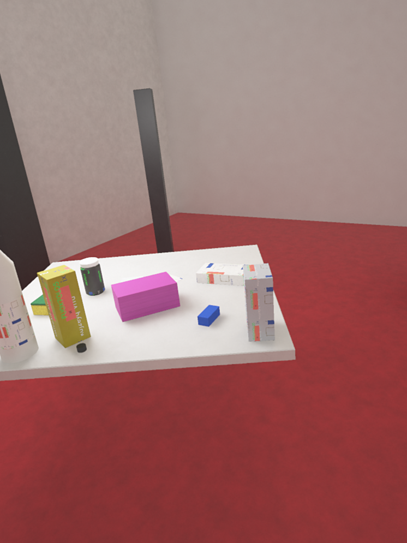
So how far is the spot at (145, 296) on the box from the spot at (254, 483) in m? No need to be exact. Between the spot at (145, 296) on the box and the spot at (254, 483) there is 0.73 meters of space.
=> 0.73 meters.
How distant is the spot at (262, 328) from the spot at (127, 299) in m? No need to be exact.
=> 0.38 meters.
